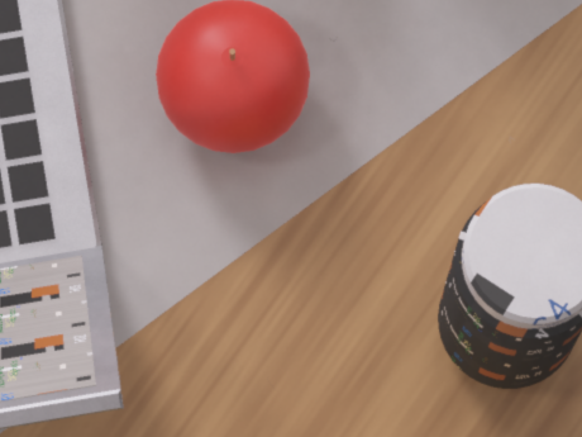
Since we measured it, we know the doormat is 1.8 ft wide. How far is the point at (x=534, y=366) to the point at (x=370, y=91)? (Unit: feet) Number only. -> 0.5
